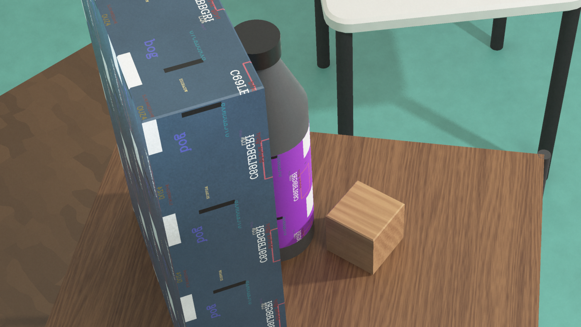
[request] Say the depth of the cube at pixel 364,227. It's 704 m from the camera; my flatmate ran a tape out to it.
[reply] About 704 millimetres, going by the photo. Is 704 m a typo?
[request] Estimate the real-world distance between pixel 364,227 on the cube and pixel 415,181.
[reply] 90 millimetres
